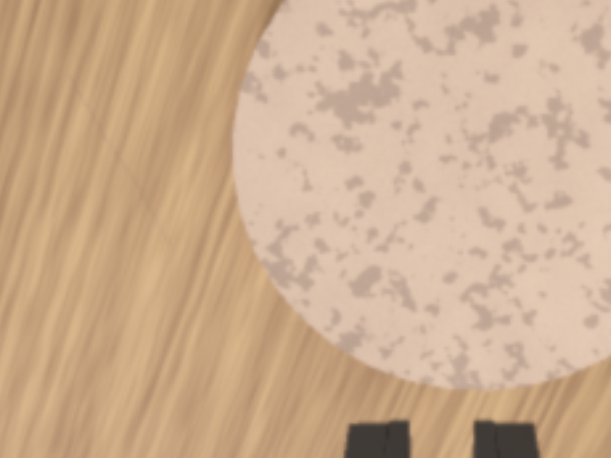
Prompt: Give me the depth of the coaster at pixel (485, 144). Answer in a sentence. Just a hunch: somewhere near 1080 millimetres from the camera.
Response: The coaster at pixel (485, 144) is at a depth of 192 millimetres.

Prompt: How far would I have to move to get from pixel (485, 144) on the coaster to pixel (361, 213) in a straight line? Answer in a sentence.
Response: A string stretched from pixel (485, 144) on the coaster to pixel (361, 213) would measure 25 millimetres.

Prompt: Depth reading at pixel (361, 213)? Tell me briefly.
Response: Along the camera's viewing axis, pixel (361, 213) is 198 millimetres out.

